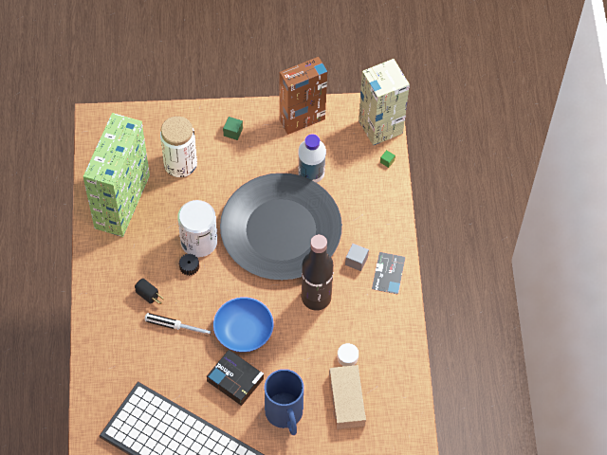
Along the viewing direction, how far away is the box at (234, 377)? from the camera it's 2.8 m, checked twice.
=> 2.8 m
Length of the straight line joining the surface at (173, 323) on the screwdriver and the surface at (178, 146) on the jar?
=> 0.34 m
